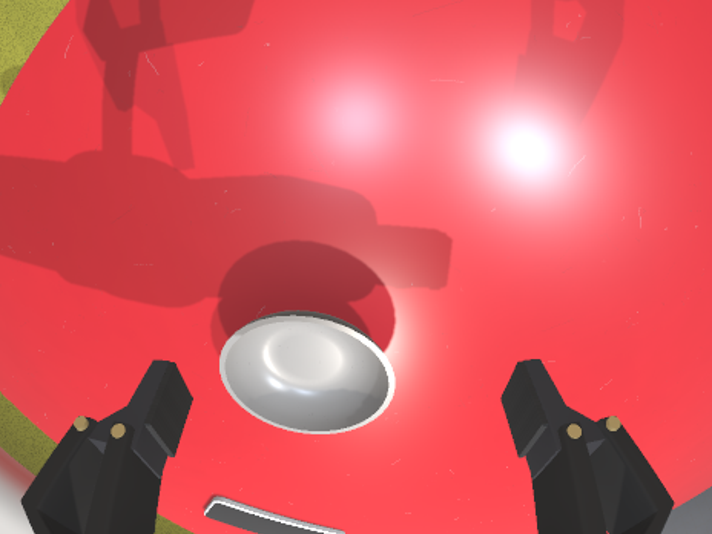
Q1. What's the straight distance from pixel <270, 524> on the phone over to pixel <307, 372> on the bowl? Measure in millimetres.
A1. About 261 mm apart.

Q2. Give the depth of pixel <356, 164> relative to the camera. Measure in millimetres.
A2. Looks like 135 mm.

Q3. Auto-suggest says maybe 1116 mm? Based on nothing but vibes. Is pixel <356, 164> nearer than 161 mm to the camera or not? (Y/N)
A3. Y

